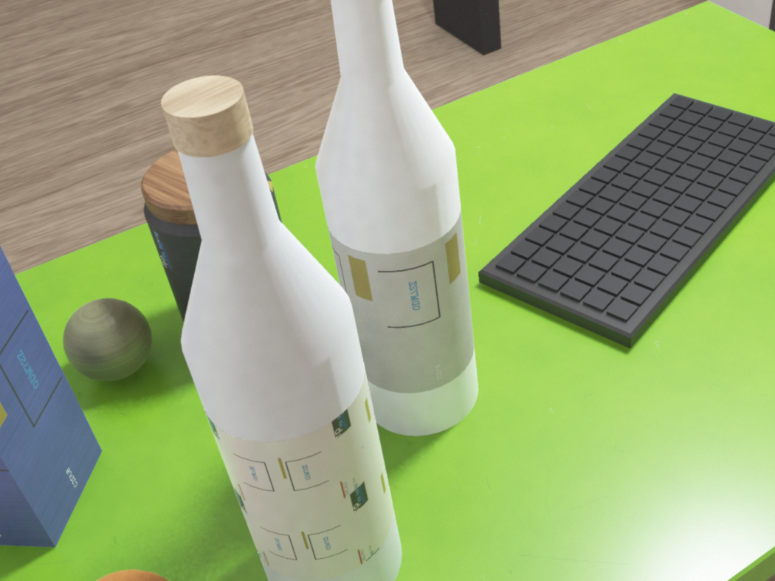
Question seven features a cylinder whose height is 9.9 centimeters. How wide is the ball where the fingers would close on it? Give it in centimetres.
5.5 centimeters.
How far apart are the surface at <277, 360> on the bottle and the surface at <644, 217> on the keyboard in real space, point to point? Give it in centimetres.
41.4 centimeters.
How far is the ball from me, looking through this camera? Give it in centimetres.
64.2 centimeters.
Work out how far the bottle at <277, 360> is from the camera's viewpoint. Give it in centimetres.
40.6 centimeters.
